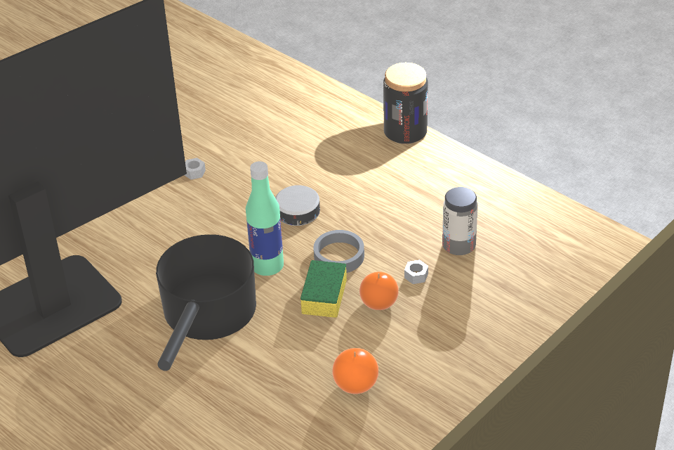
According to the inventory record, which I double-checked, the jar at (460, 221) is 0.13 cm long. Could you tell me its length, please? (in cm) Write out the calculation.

0.13 cm can't be right, so I'll go by the picture.
Depth ≈ 254.3 cm
Edge pixels: (459, 254), (461, 187)
Size in pixels = √((461 - 459)² + (254 - 187)²) = 67 px
Focal length ≈ 1410 px
Physical size = depth · size in pixels / focal length = 254.3 · 67 / 1410 = 12.1 cm
